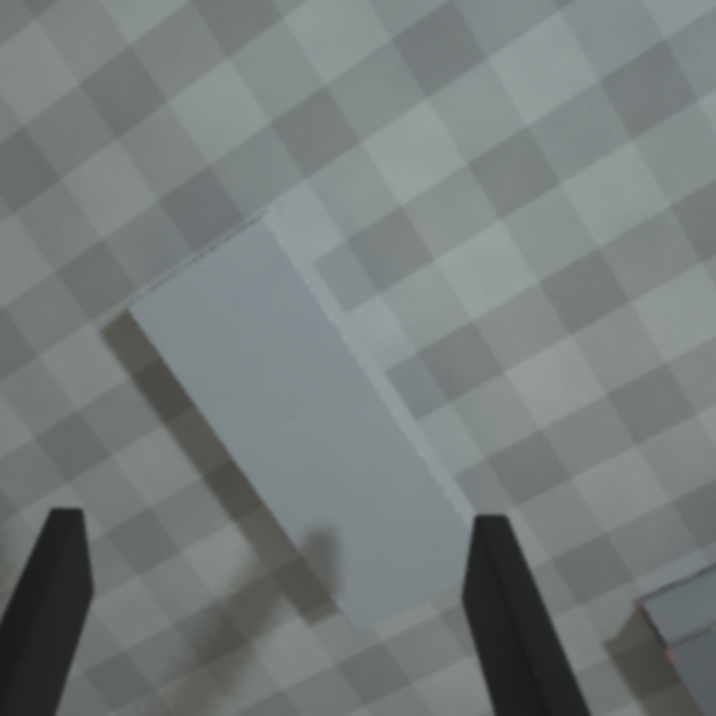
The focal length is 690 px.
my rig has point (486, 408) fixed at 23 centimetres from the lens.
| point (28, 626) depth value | 11 centimetres. |
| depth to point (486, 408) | 23 centimetres. |
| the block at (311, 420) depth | 20 centimetres. |
